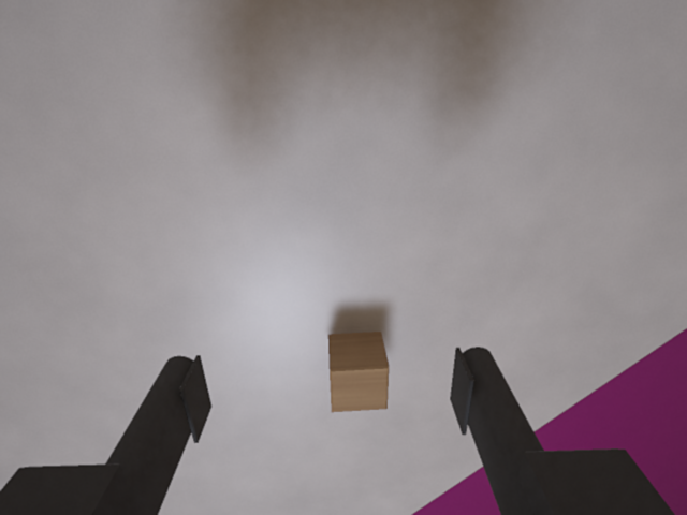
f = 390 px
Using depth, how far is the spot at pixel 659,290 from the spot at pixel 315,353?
208 millimetres.
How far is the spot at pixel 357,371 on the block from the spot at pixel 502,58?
163 millimetres.
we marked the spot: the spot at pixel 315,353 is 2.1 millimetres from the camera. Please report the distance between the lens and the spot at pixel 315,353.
2.1 millimetres can't be right. It looks like about 238 millimetres.
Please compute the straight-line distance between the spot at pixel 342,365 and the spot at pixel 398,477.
146 millimetres.
